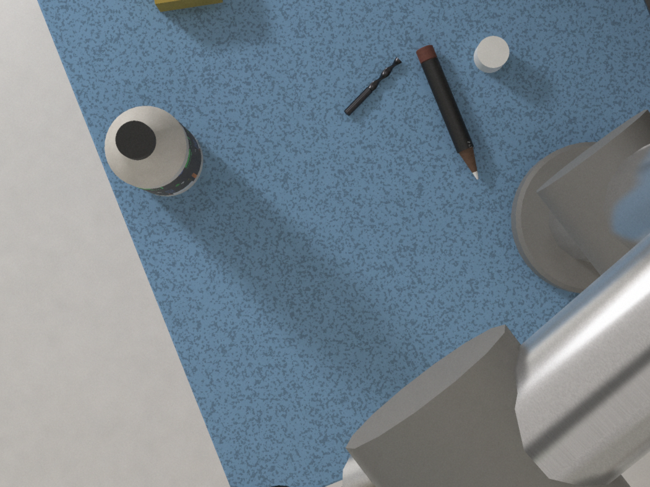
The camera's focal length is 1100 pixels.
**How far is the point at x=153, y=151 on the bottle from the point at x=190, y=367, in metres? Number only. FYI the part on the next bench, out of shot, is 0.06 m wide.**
0.237

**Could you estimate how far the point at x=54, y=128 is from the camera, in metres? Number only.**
1.916

